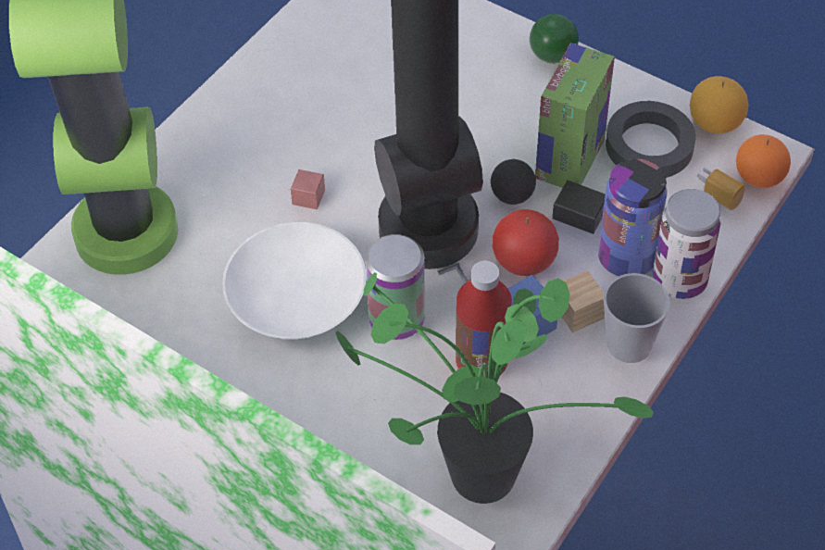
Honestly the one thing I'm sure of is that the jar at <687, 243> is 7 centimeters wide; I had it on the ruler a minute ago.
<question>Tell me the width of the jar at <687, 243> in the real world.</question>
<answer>7 centimeters</answer>
